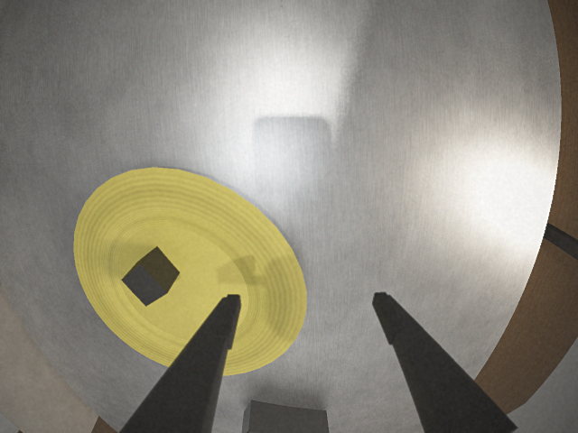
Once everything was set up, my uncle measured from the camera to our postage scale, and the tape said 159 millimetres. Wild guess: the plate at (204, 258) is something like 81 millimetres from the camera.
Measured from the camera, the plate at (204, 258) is 178 millimetres away.
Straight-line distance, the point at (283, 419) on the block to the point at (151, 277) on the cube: 239 millimetres.
